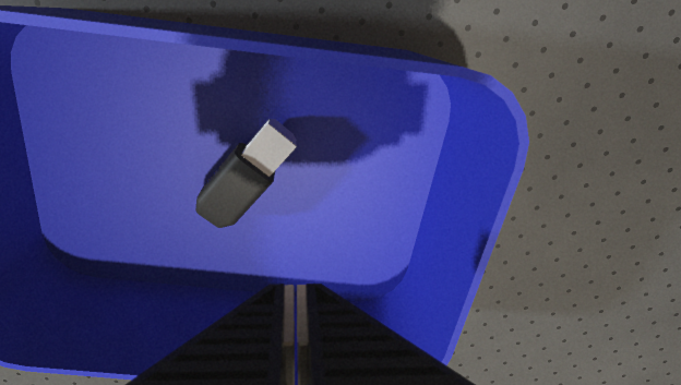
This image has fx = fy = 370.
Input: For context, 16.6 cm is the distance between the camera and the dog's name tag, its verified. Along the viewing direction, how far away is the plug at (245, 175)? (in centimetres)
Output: 13.8
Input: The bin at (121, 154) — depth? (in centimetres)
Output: 14.7
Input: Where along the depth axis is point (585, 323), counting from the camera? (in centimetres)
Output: 21.7
